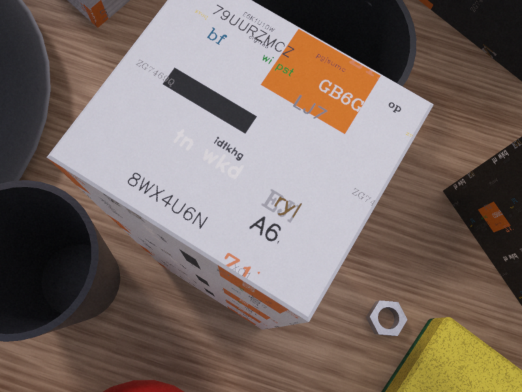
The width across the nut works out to 0.9 inches.
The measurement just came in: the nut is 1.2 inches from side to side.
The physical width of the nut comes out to 1.2 inches.
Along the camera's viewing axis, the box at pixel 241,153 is 6.5 inches out.
